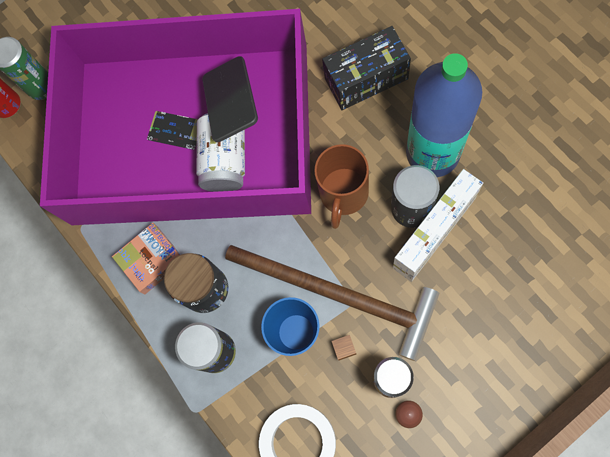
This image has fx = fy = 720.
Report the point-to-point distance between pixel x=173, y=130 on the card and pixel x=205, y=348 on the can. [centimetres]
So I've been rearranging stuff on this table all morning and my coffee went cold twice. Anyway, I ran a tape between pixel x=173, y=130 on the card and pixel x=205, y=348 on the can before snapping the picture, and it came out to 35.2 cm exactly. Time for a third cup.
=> 35.2 cm
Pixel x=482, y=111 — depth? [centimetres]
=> 103.3 cm
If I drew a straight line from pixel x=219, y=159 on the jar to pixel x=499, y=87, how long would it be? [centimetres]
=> 41.6 cm
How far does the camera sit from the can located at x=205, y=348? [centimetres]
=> 88 cm
